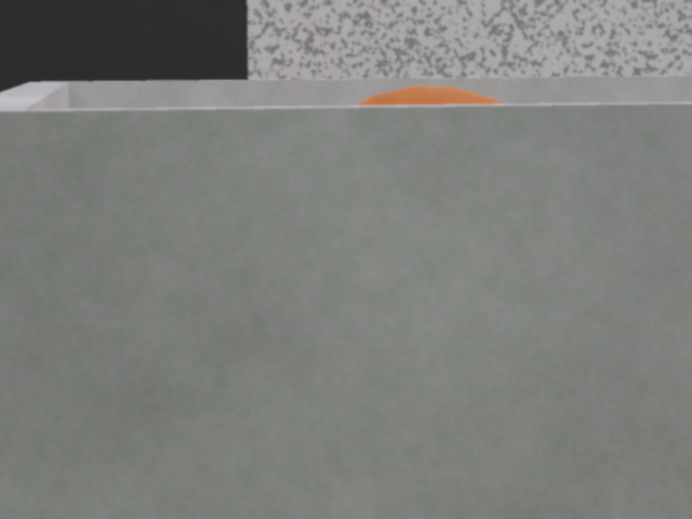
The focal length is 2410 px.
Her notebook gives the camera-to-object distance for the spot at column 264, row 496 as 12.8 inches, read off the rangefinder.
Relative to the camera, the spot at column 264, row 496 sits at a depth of 12.8 inches.
